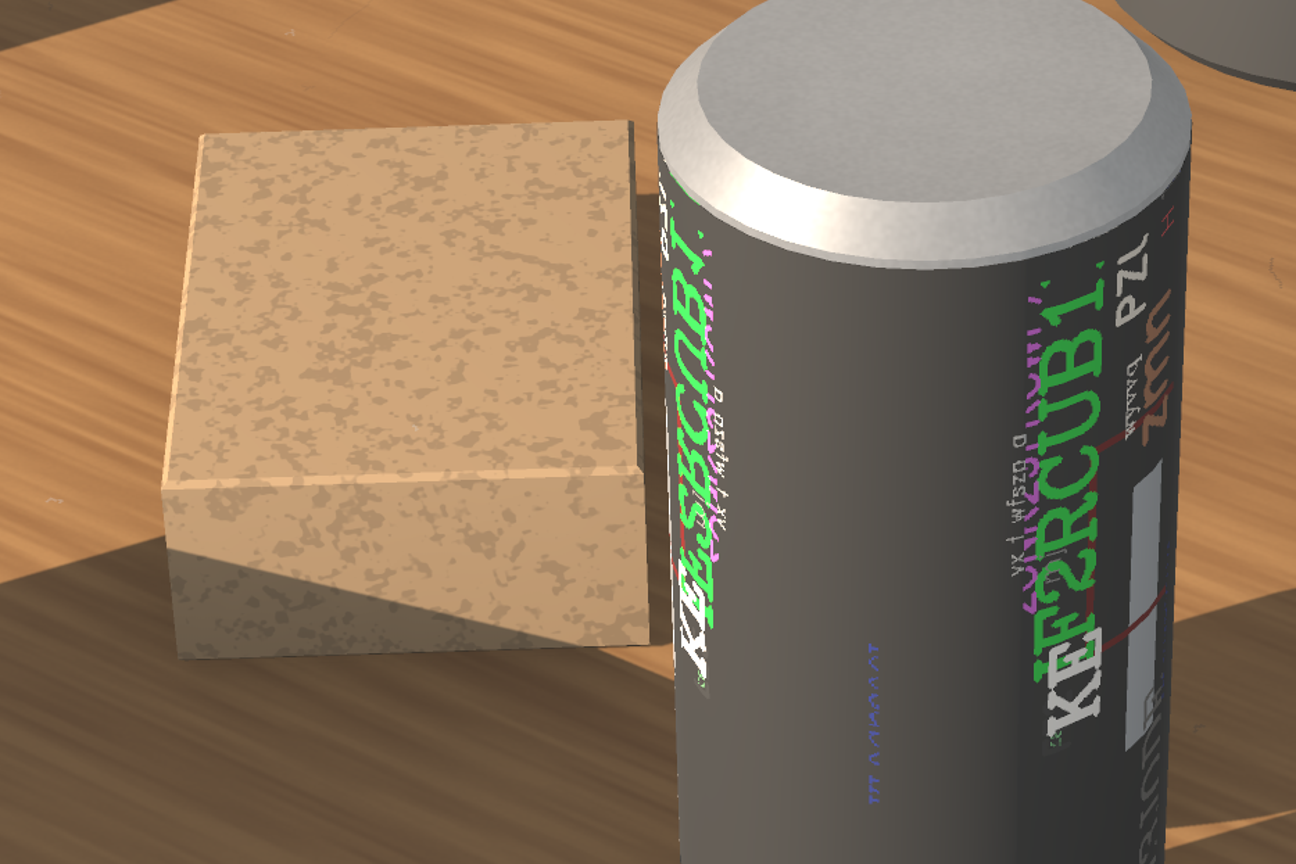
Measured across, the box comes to 6 centimetres.
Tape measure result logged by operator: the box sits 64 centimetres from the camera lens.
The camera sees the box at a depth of 64 centimetres.
